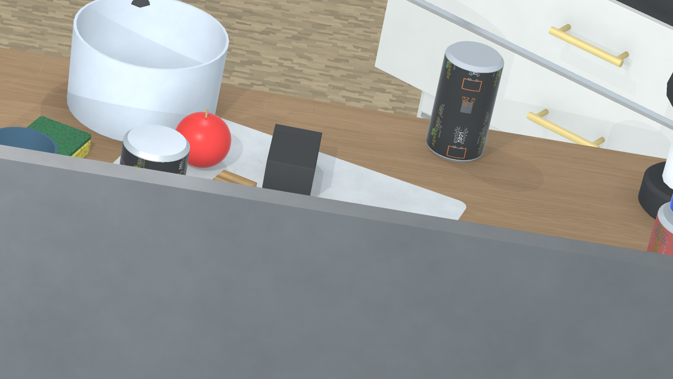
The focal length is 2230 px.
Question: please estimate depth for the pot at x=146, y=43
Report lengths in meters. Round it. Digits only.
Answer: 2.5

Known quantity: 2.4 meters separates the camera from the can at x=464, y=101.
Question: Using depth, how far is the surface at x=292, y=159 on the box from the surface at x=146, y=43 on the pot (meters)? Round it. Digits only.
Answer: 0.3

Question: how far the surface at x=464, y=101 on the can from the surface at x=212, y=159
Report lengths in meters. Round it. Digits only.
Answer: 0.3

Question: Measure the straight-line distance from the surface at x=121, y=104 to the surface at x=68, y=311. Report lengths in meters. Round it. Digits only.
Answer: 0.6

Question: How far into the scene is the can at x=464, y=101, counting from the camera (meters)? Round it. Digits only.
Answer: 2.4

